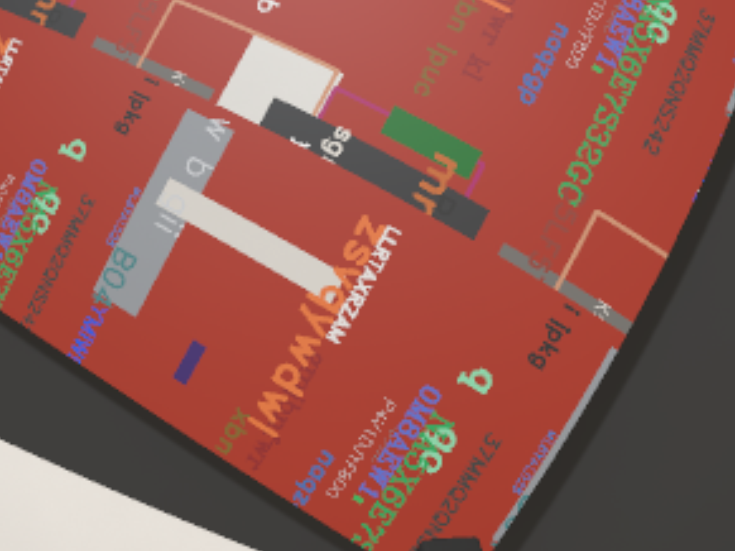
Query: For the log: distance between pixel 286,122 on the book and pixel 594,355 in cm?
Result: Around 7.6 centimeters, point to point.
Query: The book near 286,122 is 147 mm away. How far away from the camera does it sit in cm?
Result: Using the given value, 14.7 centimeters.
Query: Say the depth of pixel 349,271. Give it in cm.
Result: The depth is 14.5 centimeters.
